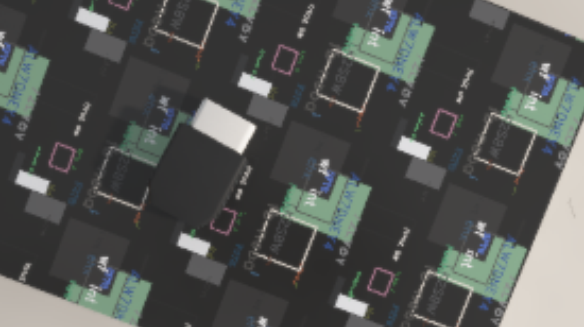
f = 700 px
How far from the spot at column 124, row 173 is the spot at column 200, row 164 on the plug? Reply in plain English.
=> It's about 3 cm.
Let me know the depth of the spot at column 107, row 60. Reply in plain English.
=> I'd say 24.8 cm.
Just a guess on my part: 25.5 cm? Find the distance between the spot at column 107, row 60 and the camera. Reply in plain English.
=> 24.8 cm from the camera.
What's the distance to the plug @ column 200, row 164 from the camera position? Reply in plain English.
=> The camera is 23.6 cm from the plug @ column 200, row 164.
